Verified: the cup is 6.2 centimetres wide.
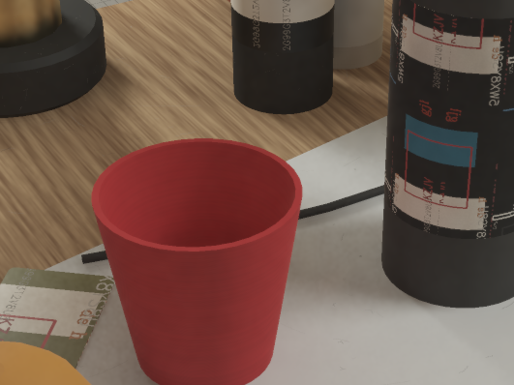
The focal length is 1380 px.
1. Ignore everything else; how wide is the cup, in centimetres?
6.2 centimetres
